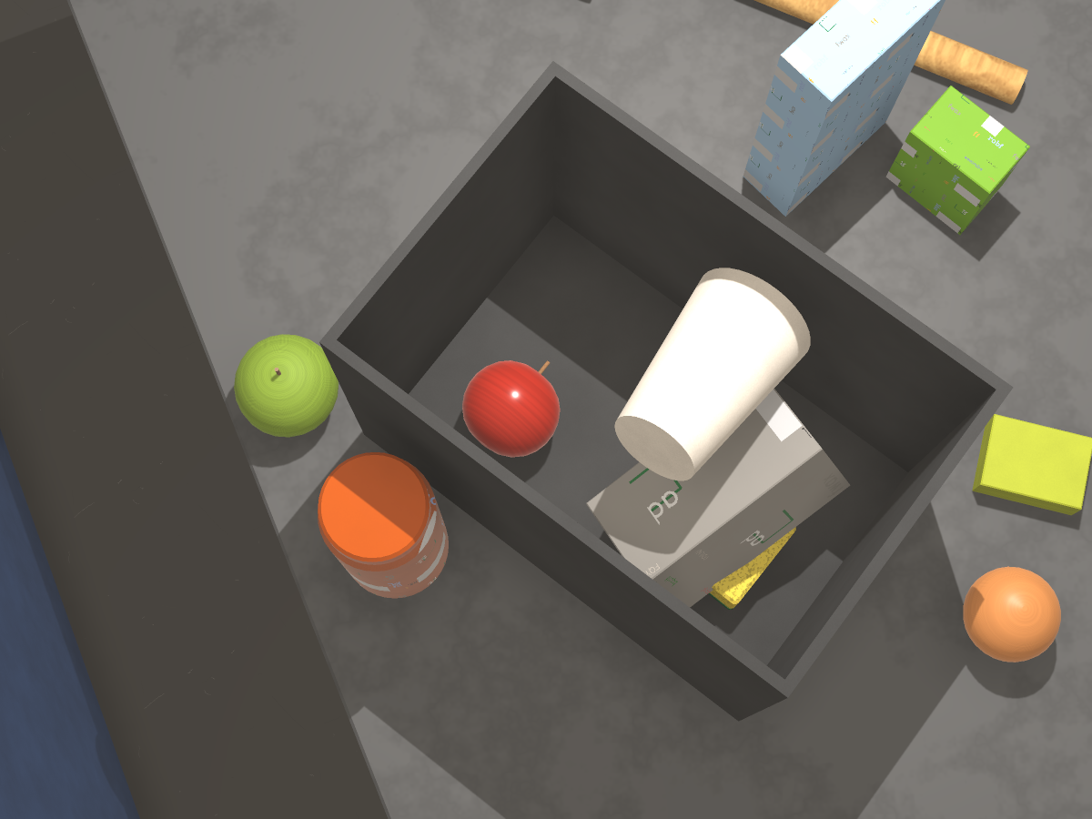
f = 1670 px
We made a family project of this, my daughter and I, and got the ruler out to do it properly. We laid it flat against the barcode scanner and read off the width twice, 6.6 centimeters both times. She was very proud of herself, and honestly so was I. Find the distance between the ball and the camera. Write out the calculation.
Physical size ≈ 5.7 cm
Edges: (963, 614), (1060, 614)
Size in pixels = 1060 - 963 = 97 px
Depth = focal length * physical size / size in pixels = 1670 * 5.7 / 97 = 98.1 cm
